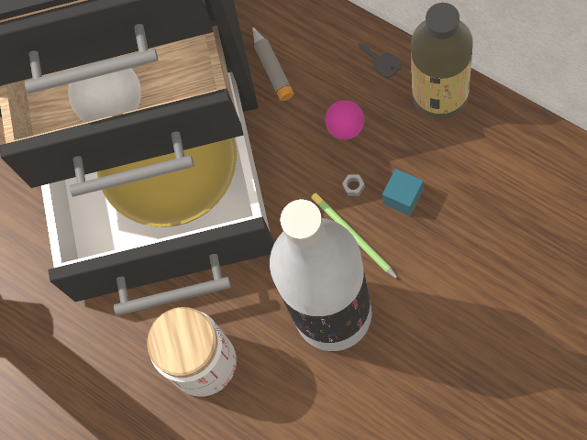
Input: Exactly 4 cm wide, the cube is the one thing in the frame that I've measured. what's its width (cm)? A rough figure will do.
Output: 4 cm
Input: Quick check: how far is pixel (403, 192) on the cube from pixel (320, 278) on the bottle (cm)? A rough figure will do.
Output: 29 cm
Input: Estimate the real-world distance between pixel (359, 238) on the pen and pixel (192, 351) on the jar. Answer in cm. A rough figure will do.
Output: 26 cm
